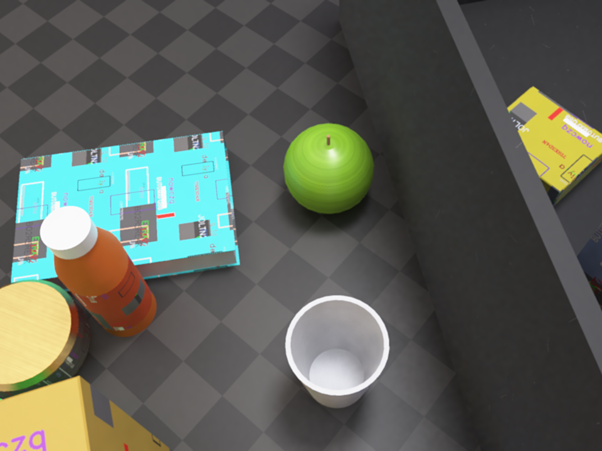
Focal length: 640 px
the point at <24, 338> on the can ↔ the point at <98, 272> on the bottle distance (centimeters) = 10
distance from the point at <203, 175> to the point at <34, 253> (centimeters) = 14.5
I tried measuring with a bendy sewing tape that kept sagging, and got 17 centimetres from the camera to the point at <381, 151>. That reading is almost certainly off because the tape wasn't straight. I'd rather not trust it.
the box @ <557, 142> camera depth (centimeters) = 53.1
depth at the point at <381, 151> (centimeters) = 57.1
